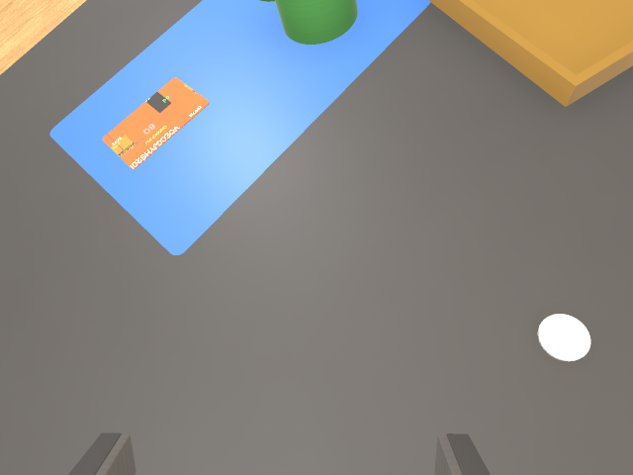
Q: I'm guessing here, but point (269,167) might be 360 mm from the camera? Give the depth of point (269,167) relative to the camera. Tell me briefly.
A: It's 309 mm away.
